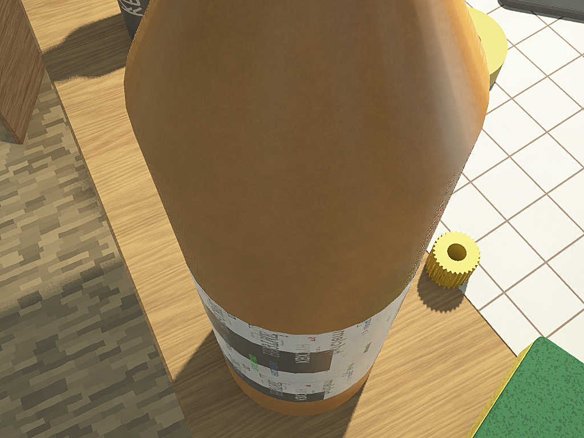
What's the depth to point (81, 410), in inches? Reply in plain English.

Somewhere near 41.5 inches.

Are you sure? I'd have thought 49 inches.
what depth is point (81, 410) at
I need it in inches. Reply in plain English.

I'd say 41.5 inches.

